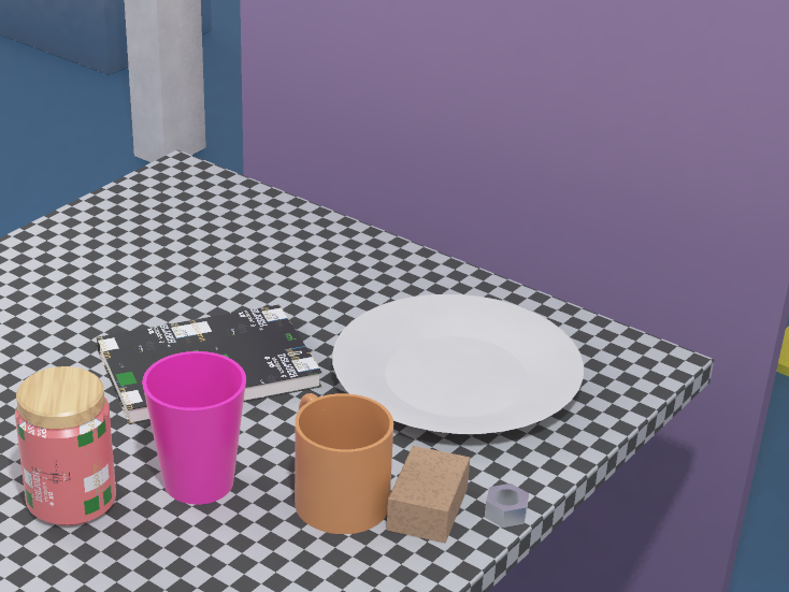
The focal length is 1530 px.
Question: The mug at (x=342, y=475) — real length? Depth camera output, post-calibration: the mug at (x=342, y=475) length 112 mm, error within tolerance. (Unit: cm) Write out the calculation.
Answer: Physical size ≈ 11.2 cm (from the question)
So the length is 11.2 cm.
